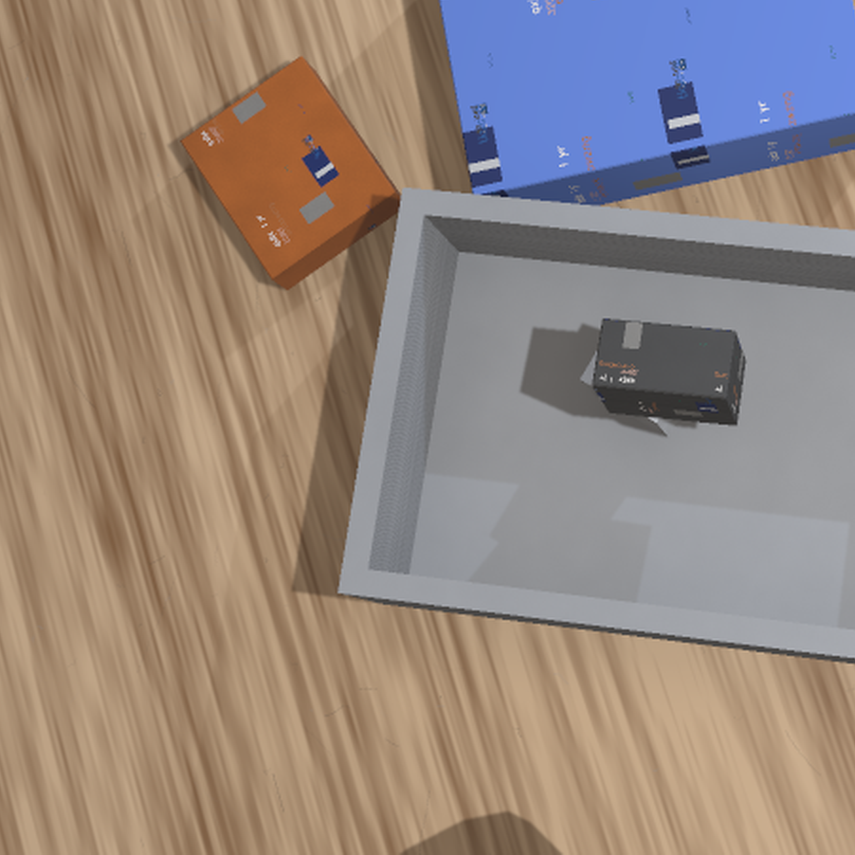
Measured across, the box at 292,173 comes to 8 cm.
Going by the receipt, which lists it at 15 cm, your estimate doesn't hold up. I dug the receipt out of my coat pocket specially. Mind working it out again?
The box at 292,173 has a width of 15 cm.
